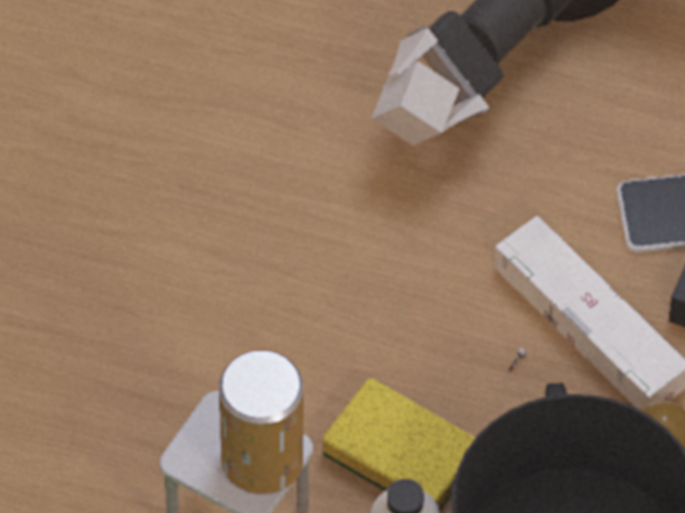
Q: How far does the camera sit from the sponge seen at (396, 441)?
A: 4.4 m
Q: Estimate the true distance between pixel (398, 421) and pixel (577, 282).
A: 0.2 m
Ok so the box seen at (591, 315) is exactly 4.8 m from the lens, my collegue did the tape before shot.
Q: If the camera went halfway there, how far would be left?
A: 2.4 m
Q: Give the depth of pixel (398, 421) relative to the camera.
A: 4.8 m
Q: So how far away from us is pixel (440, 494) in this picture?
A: 4.7 m
